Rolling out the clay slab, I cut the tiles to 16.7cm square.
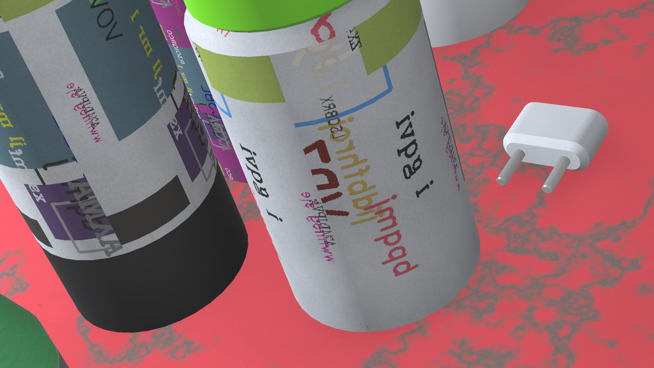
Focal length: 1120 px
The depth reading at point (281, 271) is 43.8cm.
